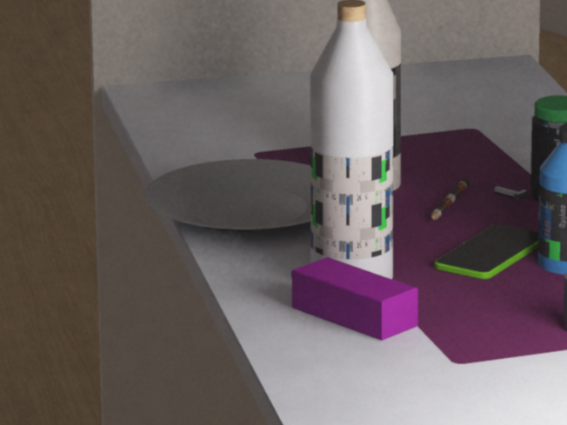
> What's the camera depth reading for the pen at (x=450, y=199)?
The depth is 3.73 metres.
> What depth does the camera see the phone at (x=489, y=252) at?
It's roughly 3.57 metres from the lens.
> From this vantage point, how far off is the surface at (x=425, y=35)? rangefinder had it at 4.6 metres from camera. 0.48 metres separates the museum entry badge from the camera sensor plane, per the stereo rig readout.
I'll go with the given 4.6 metres.
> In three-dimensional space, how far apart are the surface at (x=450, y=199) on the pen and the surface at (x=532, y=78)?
It comes to 0.54 metres.
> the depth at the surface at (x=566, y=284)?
That's 3.65 metres.
